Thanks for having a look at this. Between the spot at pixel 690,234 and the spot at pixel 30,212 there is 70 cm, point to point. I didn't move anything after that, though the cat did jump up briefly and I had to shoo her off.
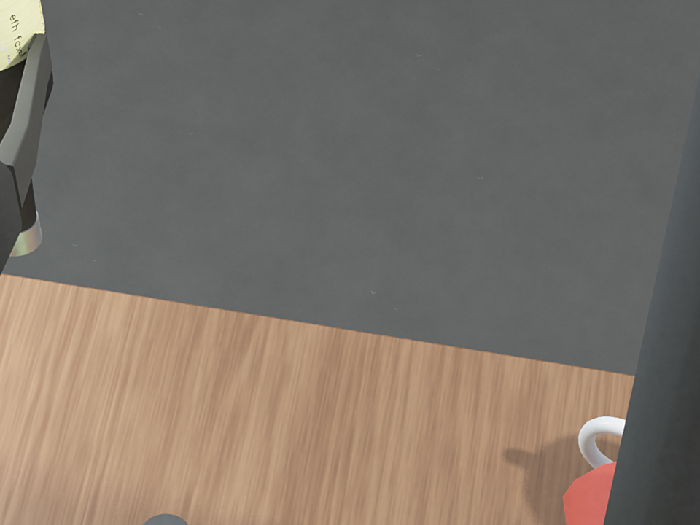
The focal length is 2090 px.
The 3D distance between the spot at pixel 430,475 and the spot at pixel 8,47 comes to 48.4 cm.
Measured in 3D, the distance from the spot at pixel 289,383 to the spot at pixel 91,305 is 18.1 cm.
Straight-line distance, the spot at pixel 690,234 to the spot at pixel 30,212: 70 cm.
